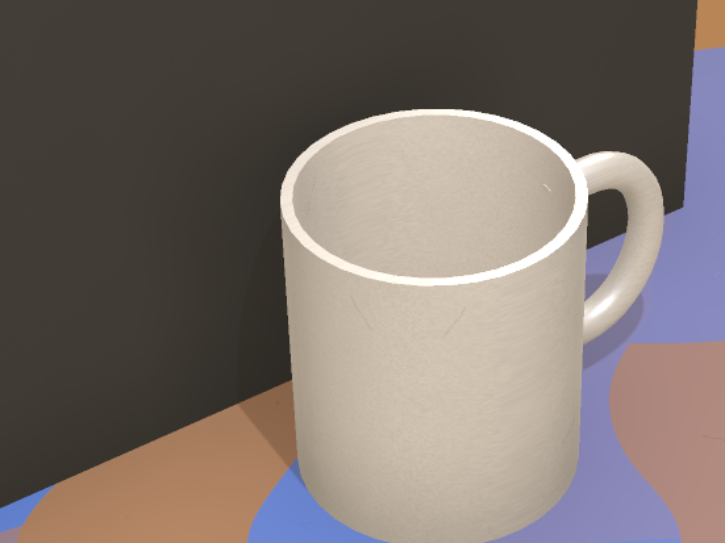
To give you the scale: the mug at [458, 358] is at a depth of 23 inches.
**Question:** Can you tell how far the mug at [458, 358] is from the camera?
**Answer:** 23 inches

